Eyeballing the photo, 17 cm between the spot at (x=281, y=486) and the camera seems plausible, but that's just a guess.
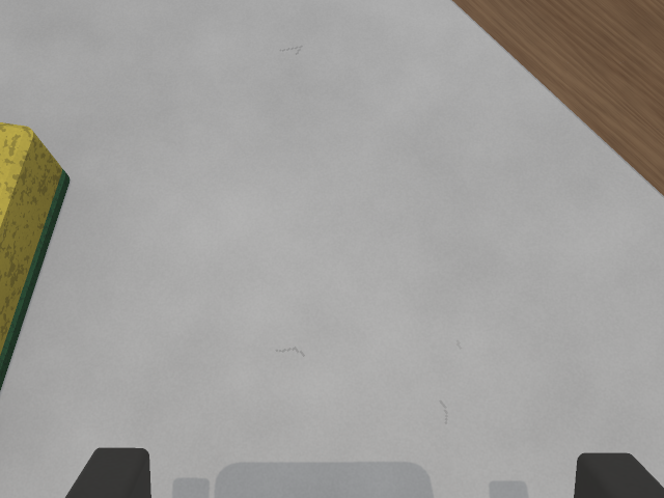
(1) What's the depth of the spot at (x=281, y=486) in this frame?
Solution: 18.7 cm.
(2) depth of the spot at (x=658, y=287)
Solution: 20.8 cm.
